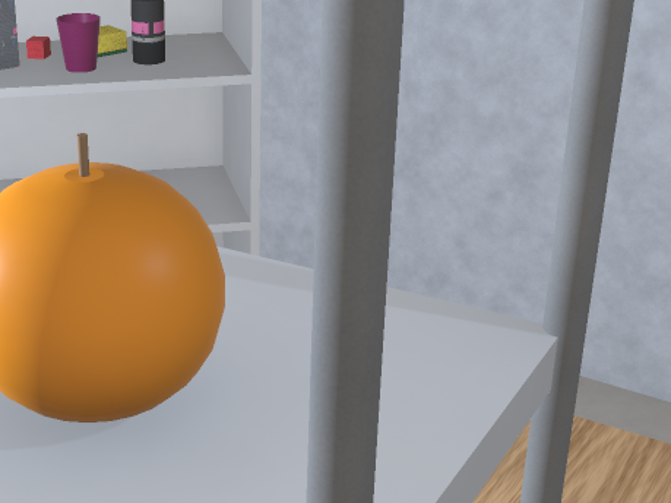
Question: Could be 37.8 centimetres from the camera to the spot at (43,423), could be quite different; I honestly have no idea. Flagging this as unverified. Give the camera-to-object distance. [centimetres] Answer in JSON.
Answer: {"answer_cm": 30}

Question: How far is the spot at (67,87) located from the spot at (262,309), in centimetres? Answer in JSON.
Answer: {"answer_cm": 176.9}

